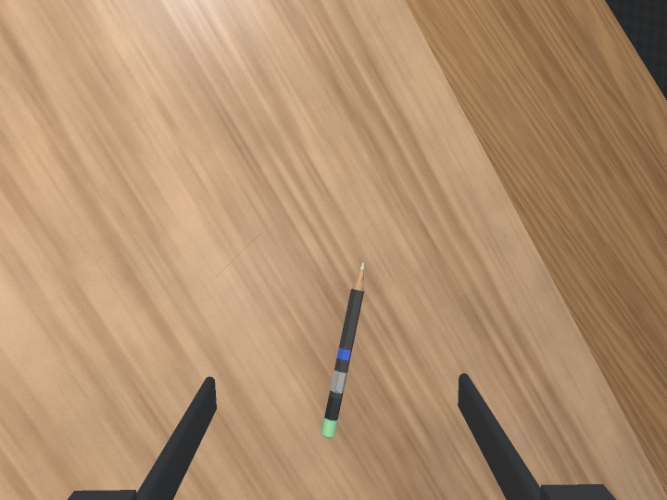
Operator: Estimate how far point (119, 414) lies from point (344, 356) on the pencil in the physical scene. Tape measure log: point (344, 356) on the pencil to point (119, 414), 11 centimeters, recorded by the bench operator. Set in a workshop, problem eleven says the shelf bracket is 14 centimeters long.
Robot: 11 centimeters
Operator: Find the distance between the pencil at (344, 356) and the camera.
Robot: approx. 23.4 centimeters
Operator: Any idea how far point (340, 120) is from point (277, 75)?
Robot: approx. 3.9 centimeters
